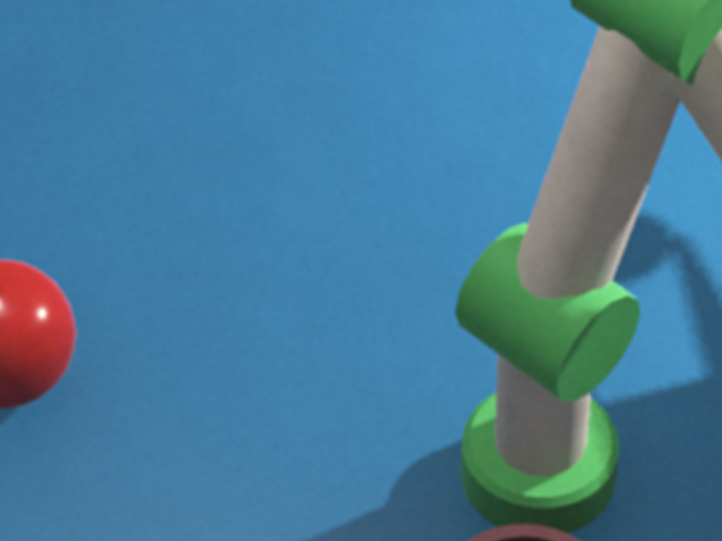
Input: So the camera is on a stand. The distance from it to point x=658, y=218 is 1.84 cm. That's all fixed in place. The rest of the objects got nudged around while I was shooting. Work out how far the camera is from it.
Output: That 1.84 cm doesn't fit this picture. I'd estimate 1.84 meters.
